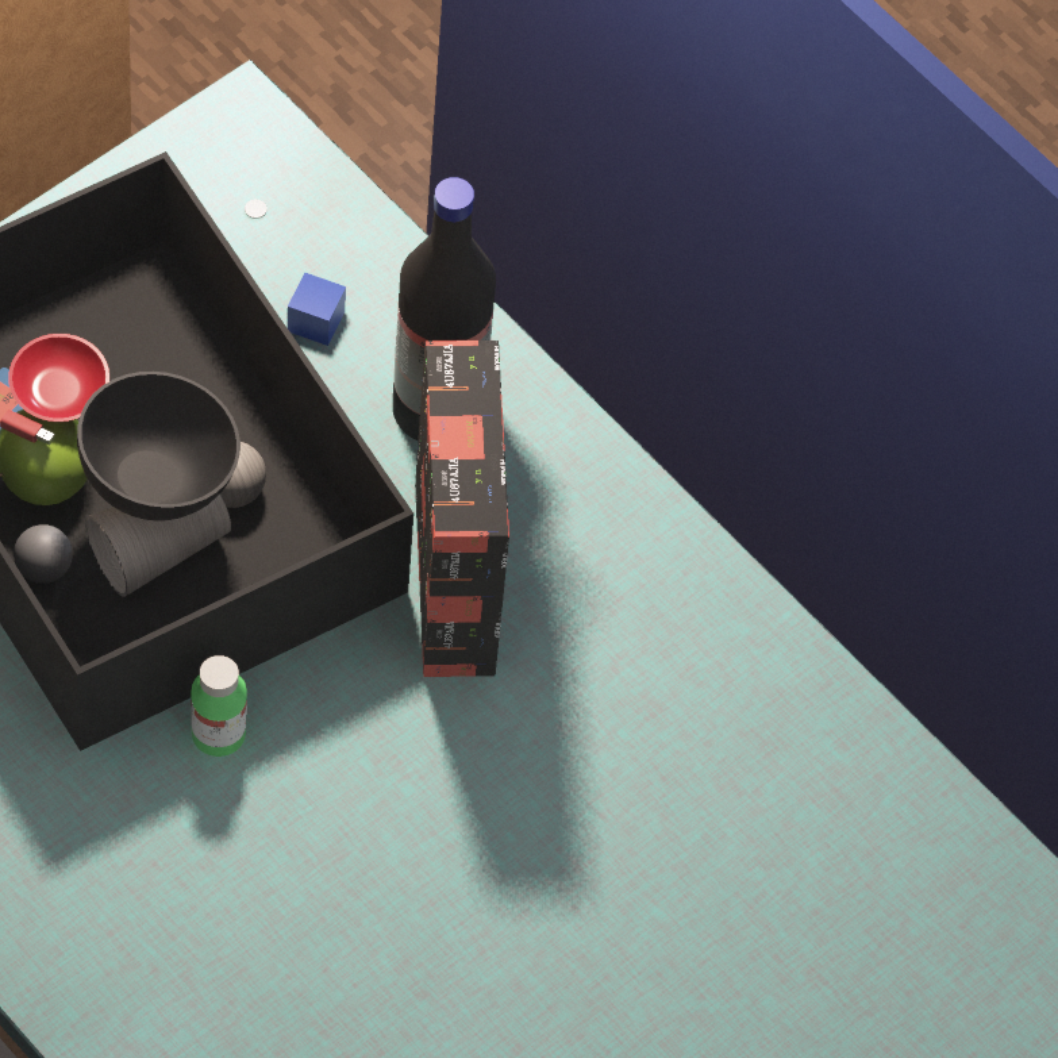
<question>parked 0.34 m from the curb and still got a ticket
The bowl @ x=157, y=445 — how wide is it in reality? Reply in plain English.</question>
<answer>It measures about 0.13 m.</answer>
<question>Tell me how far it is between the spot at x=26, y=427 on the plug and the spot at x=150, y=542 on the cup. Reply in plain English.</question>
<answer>Estimated: 0.14 m.</answer>
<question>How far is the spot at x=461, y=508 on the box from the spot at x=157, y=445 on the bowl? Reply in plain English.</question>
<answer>Straight line: 0.31 m.</answer>
